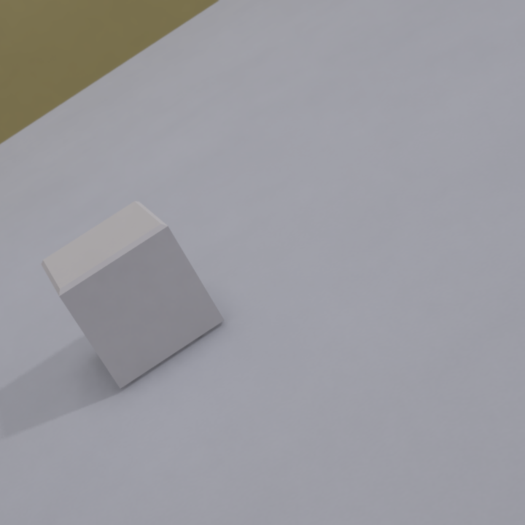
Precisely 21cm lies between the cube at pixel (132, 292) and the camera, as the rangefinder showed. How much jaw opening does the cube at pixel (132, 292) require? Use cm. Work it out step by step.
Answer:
Distance from the camera ≈ 21.0 cm (your figure)
Opposite edges: (79, 326), (186, 258)
Apparent size = √((186 − 79)² + (326 − 258)²) = 127 px
Focal length ≈ 1060 px
Physical size = distance from the camera × apparent size / focal length = 21.0 × 127 / 1060 = 2.5 cm
